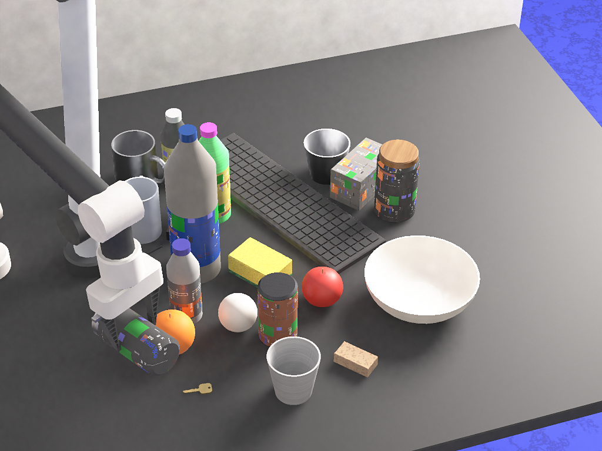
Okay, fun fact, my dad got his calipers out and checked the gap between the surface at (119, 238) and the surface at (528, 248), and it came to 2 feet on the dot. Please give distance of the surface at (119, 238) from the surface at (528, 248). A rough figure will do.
According to the information above, 2 feet.
